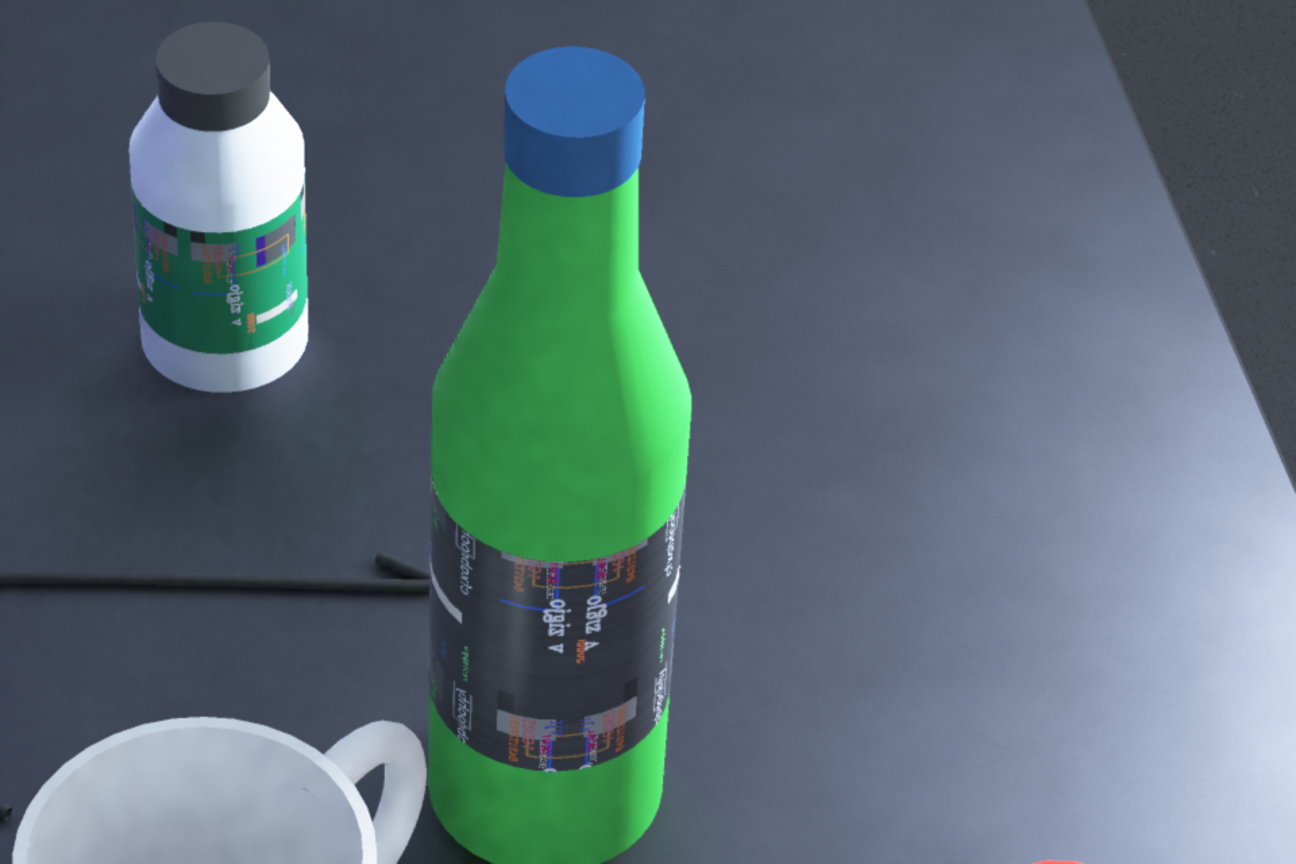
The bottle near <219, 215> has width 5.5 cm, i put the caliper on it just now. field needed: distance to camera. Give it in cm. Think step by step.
True size = 5.5 cm (from the question)
Opposite edges: (133, 211), (304, 203)
Size in the image = √((304 − 133)² + (211 − 203)²) = 171 px
Focal length ≈ 3920 px
Distance from the camera = focal length × true size ÷ size in the image = 3920 × 5.5 ÷ 171 = 126.1 cm
